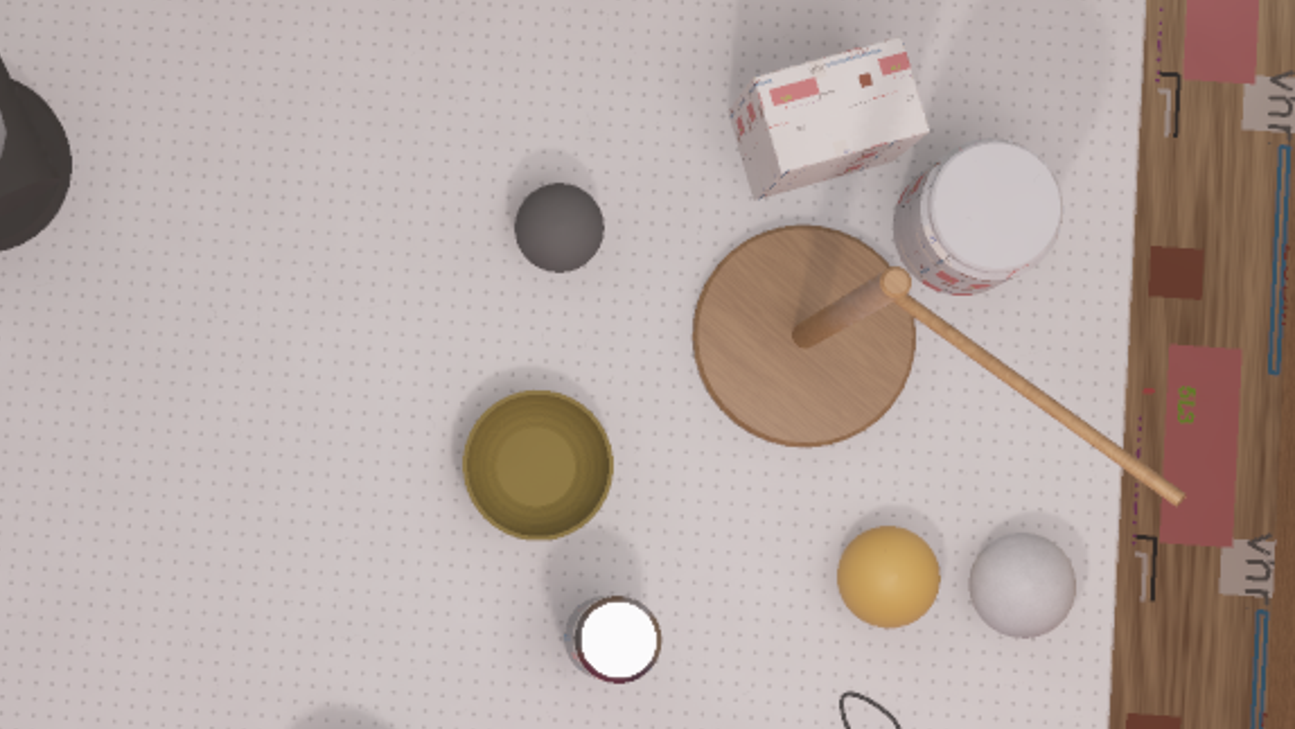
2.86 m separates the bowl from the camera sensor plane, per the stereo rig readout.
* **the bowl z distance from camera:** 2.86 m
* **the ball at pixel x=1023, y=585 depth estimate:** 2.78 m
